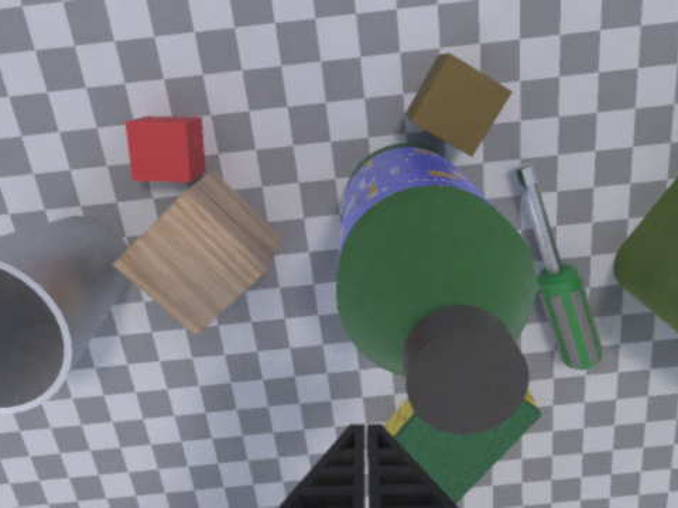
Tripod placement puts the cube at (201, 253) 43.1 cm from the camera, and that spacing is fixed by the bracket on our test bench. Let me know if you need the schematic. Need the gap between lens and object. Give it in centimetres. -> Using the given value, 43.1 cm.
